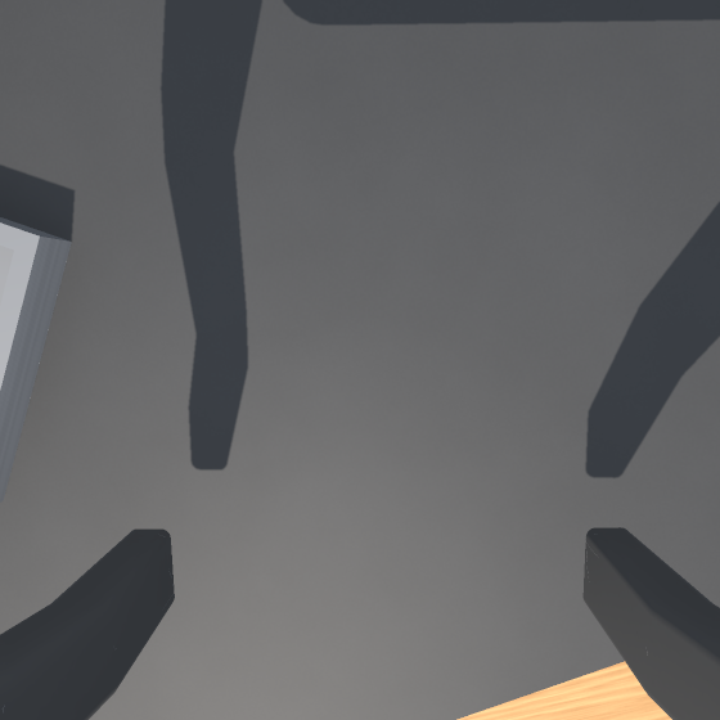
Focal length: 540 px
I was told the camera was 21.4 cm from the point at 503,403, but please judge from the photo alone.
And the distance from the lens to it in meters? about 0.146 metres
